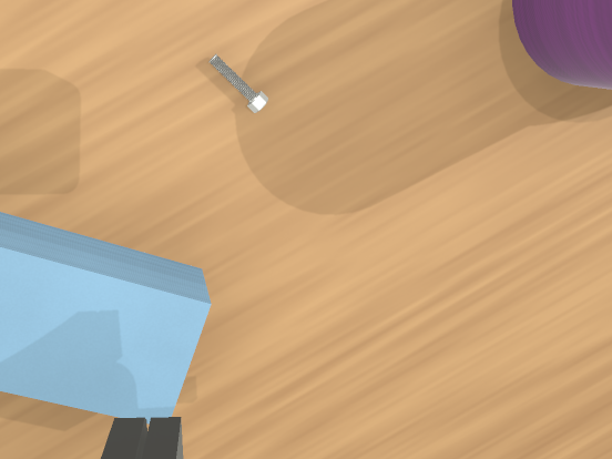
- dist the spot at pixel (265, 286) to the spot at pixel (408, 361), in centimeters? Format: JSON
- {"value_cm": 7.1}
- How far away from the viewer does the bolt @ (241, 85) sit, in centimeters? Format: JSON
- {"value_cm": 23.7}
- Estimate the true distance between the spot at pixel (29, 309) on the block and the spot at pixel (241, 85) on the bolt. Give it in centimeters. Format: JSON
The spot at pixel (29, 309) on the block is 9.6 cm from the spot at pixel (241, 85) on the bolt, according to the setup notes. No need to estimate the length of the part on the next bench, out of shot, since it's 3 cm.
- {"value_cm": 9.6}
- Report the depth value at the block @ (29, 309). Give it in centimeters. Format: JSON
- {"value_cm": 19.7}
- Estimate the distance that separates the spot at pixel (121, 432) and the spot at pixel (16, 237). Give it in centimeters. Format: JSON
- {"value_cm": 11.2}
